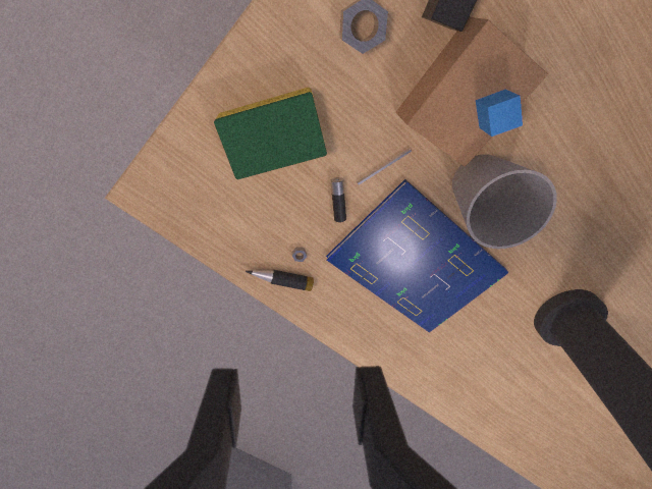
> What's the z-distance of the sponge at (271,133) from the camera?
39 centimetres.
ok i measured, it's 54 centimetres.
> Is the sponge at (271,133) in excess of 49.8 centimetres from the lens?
Yes.
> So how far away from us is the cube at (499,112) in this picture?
48.9 centimetres.
